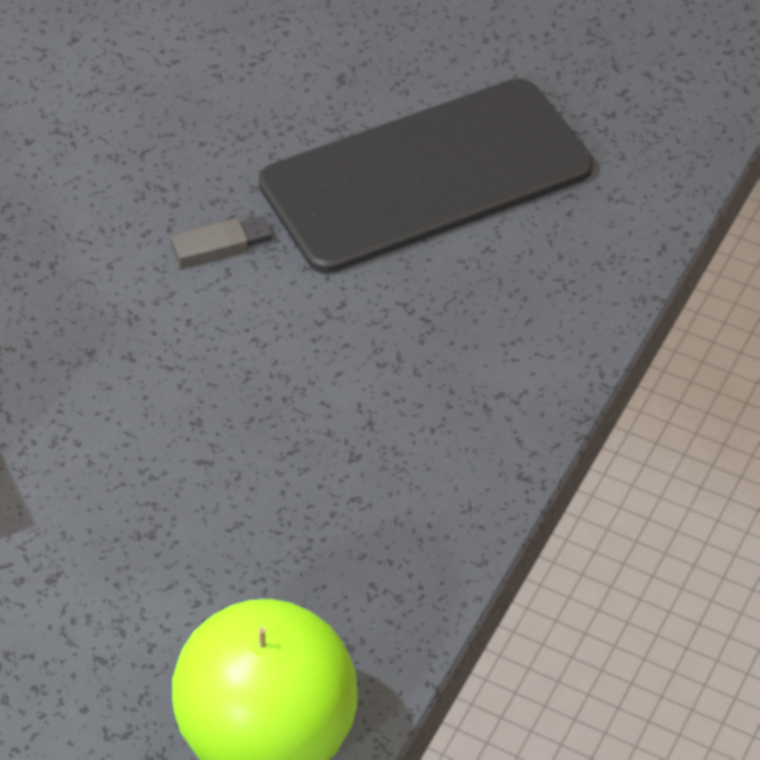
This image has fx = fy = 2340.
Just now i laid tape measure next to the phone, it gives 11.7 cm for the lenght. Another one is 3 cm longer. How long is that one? It works out to 14.7 cm.
